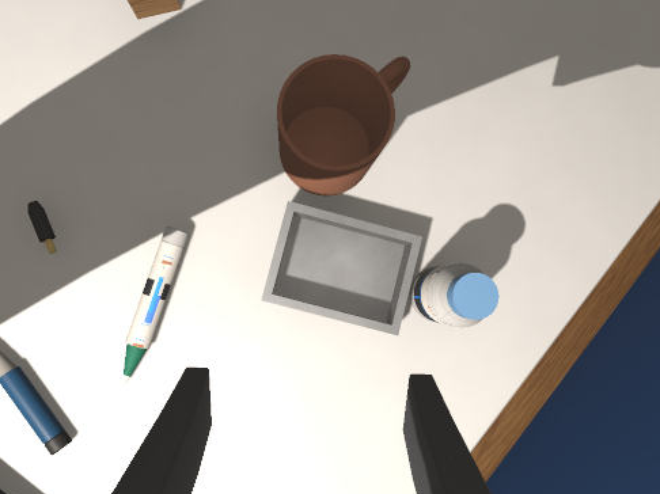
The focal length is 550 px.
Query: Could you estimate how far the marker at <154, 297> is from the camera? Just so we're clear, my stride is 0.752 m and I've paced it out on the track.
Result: 0.404 m
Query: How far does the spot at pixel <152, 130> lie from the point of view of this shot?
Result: 0.431 m
